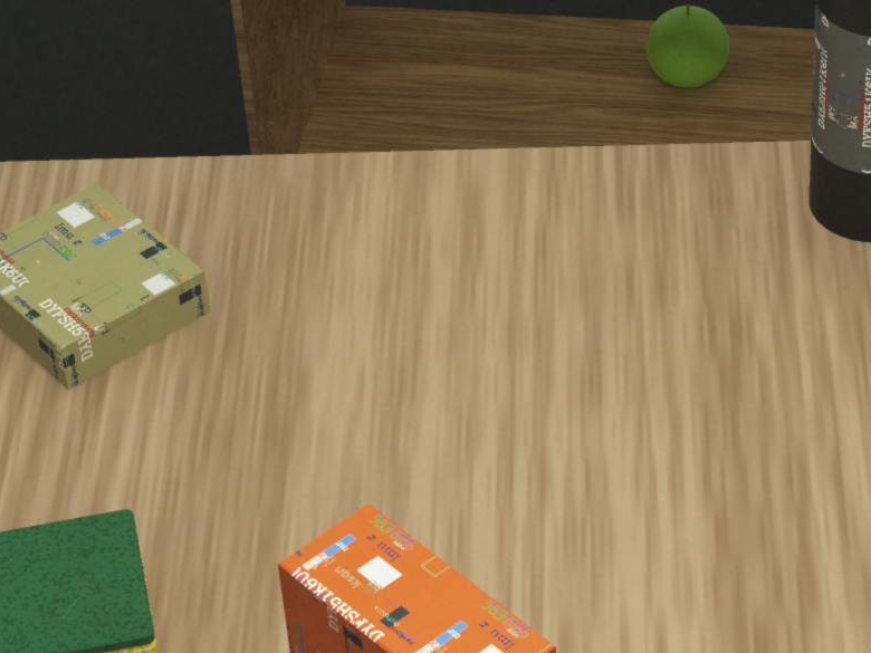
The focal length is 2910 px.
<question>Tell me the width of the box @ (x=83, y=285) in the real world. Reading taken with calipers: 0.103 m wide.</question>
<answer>0.103 m</answer>
